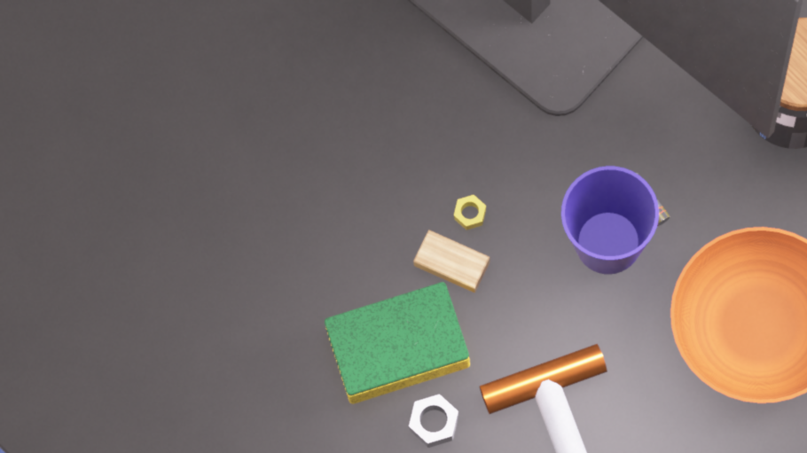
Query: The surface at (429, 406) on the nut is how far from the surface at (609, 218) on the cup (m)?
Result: 0.24
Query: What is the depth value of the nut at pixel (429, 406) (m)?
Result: 2.79
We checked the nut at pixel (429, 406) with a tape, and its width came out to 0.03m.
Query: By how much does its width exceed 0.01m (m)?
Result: 0.02
